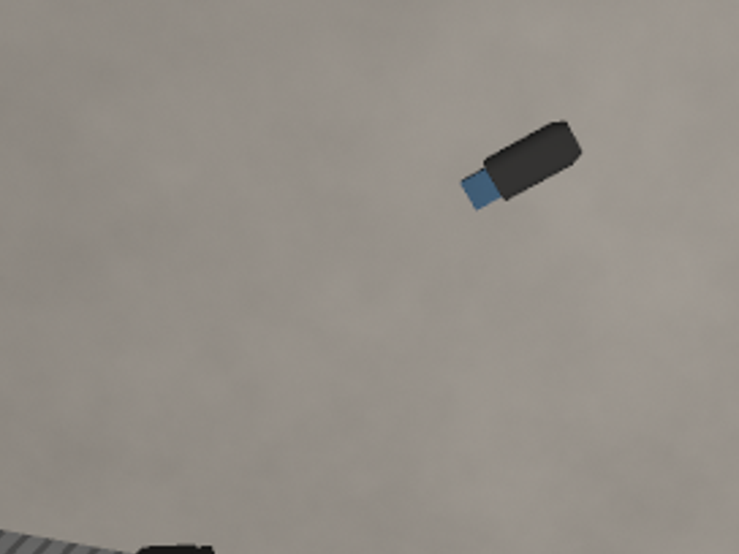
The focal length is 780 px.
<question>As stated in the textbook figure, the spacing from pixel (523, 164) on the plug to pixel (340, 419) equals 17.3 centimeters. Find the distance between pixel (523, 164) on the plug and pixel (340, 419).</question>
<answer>The segment joining pixel (523, 164) on the plug and pixel (340, 419) has a length of 17.3 centimeters.</answer>
